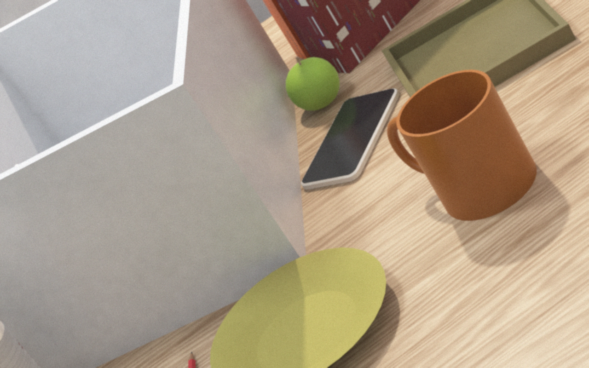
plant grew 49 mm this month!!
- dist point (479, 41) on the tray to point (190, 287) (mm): 413
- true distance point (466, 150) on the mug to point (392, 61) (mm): 331
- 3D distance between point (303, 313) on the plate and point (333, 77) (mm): 358
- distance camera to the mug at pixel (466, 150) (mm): 1099
